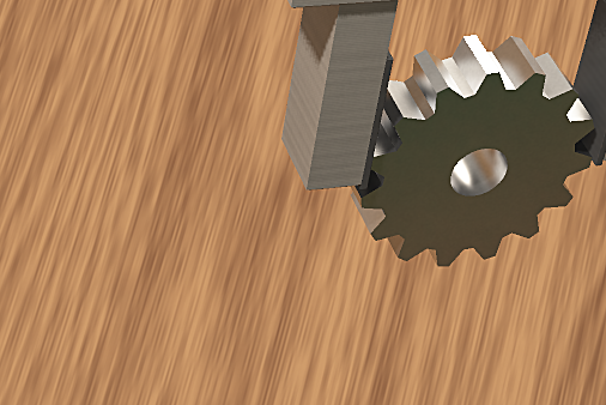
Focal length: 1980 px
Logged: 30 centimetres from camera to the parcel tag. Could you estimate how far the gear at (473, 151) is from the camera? 44.6 centimetres
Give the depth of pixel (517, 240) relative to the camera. 178.7 centimetres
